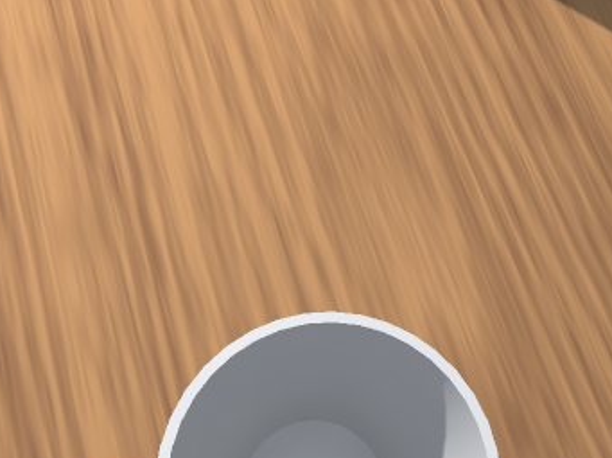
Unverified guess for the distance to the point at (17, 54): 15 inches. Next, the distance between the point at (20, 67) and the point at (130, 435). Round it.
7 inches
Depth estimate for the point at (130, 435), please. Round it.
12 inches
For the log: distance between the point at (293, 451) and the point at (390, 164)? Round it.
5 inches
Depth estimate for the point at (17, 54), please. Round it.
14 inches
